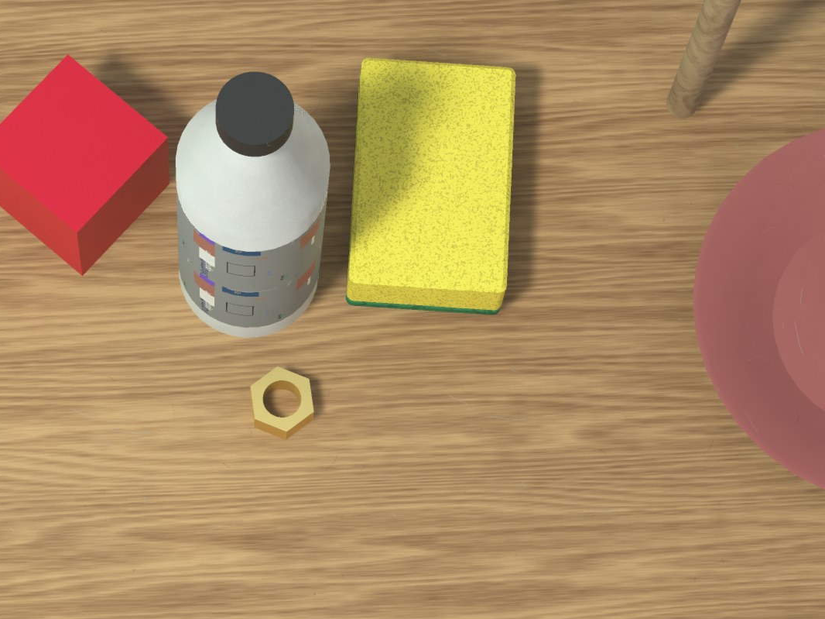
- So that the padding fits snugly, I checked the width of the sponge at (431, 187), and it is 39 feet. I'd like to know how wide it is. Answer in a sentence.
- 39 feet can't be right. It looks like about 0.2 feet.
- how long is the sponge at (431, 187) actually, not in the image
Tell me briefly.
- Roughly 0.4 feet.
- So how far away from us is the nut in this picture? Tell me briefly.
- Maybe 4.4 feet.
